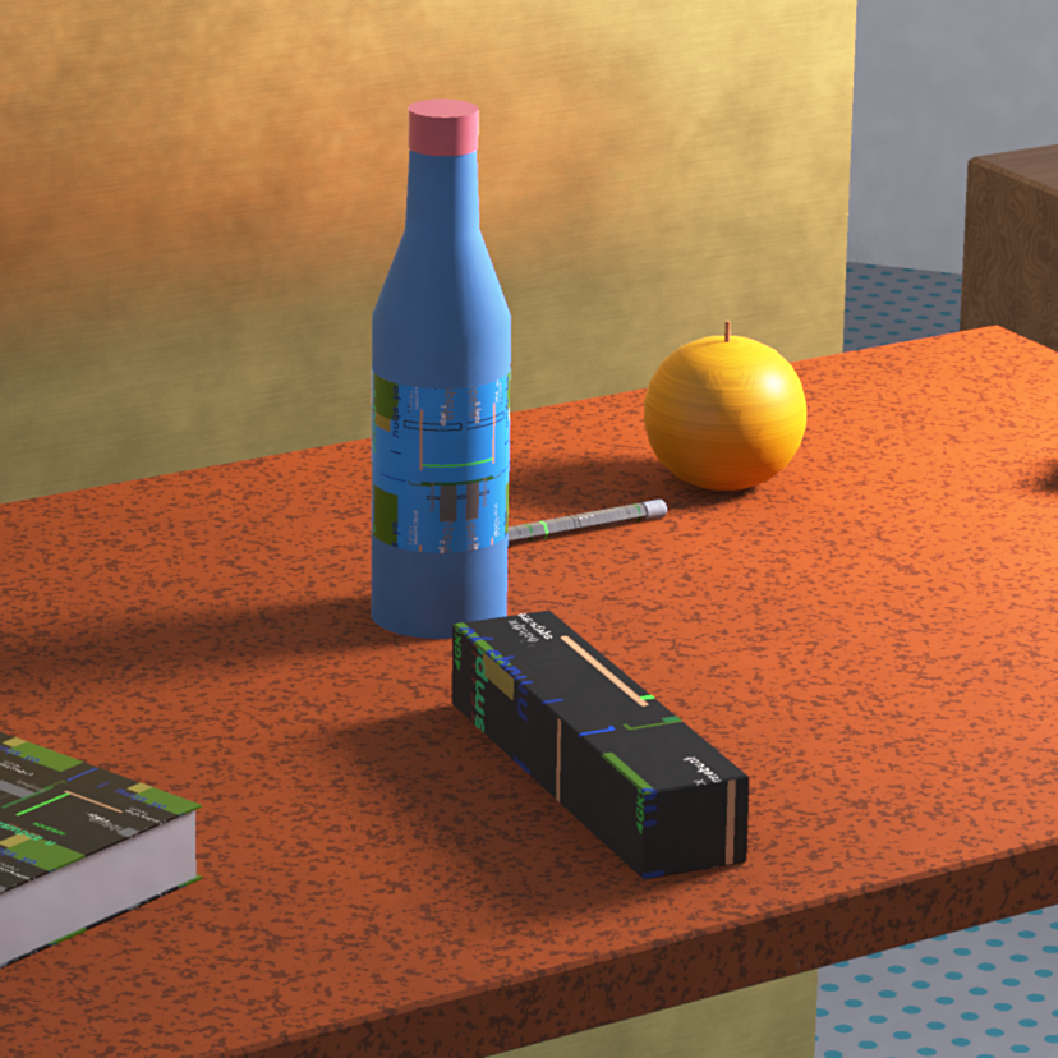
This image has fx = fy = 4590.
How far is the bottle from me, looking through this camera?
1.97m.
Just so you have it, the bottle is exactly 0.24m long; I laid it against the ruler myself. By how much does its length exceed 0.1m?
0.14m.
